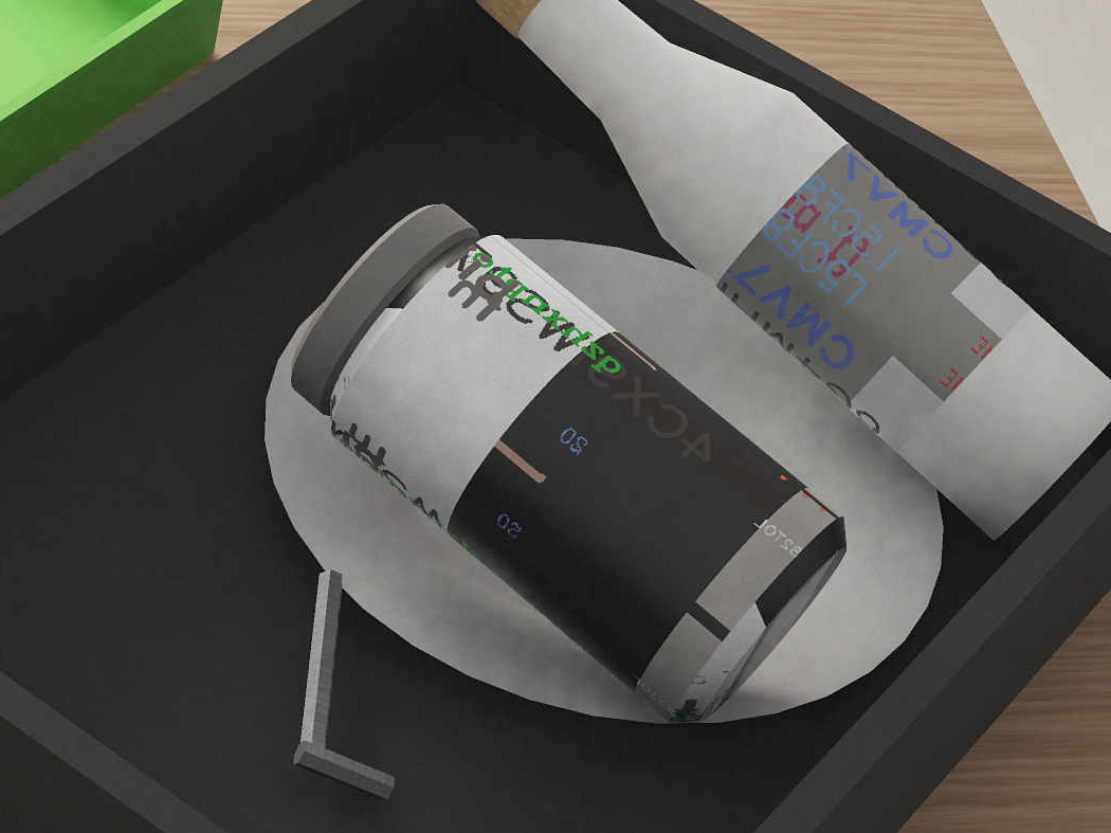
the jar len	15.6 centimeters
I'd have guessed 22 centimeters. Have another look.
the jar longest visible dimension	15.6 centimeters
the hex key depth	89.9 centimeters
